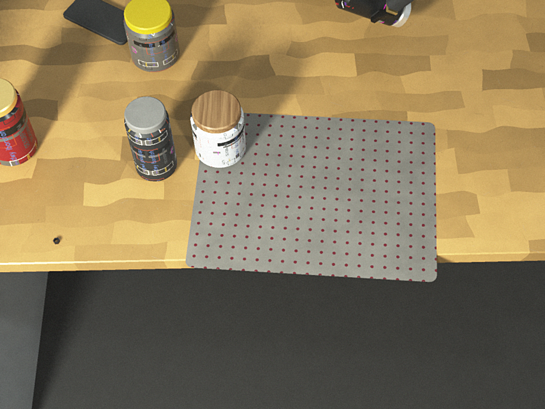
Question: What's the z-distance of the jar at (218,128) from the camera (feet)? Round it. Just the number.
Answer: 5

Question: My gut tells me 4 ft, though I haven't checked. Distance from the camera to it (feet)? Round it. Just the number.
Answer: 5

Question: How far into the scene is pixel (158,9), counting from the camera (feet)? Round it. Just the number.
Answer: 5

